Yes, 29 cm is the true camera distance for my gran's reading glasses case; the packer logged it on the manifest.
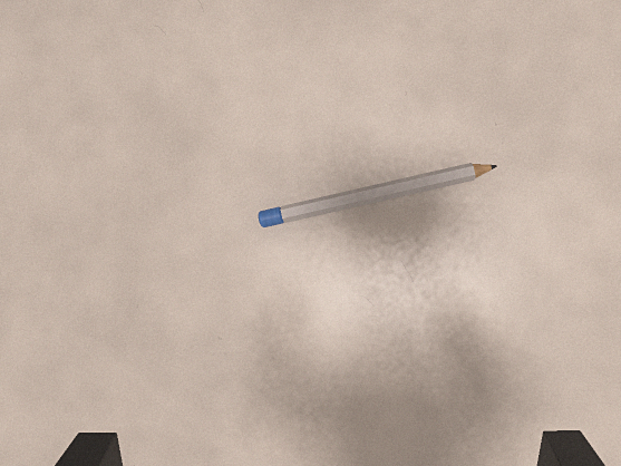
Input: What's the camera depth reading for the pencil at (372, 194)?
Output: 28 cm
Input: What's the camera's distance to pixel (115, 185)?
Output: 30.9 cm
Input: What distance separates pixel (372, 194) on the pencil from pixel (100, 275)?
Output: 15.5 cm
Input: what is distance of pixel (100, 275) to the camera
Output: 31 cm
